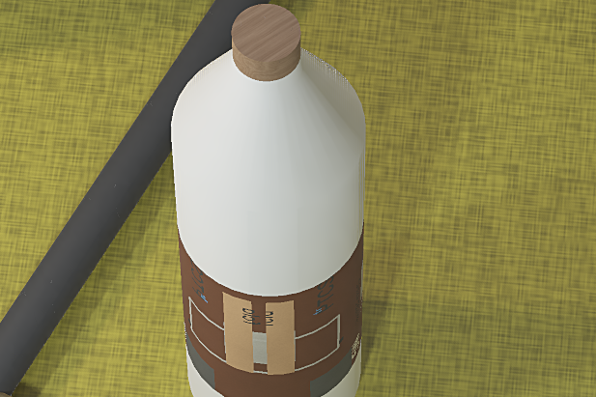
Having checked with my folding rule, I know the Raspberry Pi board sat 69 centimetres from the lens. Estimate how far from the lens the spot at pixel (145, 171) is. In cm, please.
183 centimetres
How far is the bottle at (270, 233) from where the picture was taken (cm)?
159 centimetres
